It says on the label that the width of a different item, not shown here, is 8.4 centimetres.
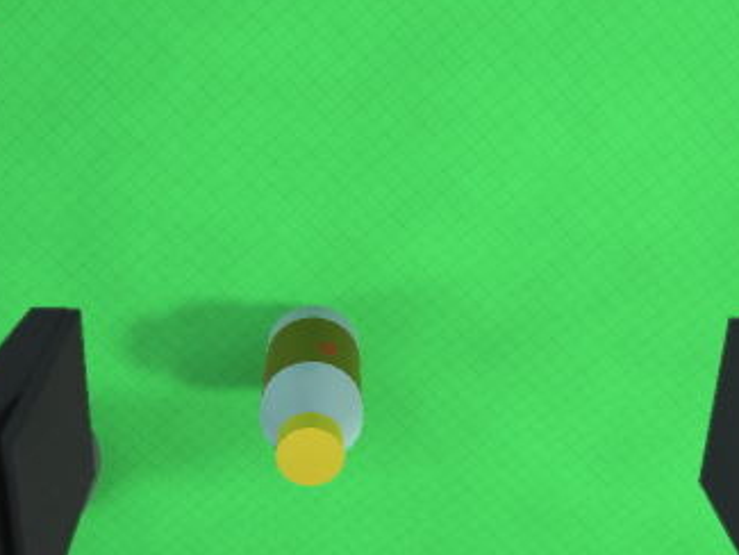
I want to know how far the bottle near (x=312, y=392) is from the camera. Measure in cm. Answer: roughly 46 centimetres
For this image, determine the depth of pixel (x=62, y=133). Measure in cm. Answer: roughly 48.9 centimetres
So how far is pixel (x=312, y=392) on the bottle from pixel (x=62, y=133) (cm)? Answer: roughly 17.9 centimetres
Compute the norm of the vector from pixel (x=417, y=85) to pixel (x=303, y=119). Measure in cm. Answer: roughly 5.8 centimetres
